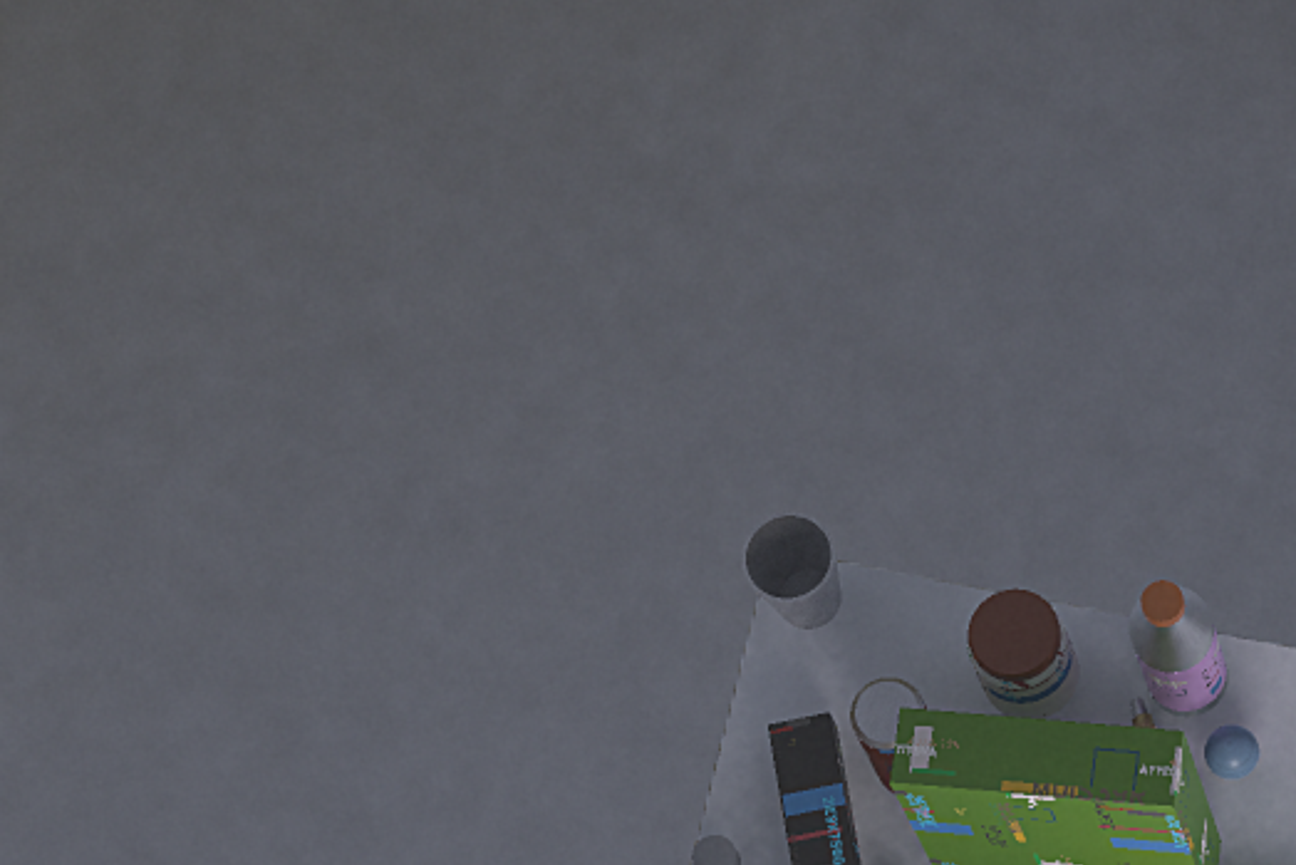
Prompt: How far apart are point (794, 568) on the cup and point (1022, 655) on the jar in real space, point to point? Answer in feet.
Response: 0.7 feet

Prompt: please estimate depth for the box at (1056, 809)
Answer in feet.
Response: About 13.9 feet.

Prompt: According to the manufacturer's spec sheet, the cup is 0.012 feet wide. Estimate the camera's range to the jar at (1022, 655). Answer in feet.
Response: About 14.5 feet from the camera.

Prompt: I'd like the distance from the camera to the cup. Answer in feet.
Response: It's about 15 feet away.

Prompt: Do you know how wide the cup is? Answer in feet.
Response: 0.012 feet can't be right. It looks like about 0.3 feet.

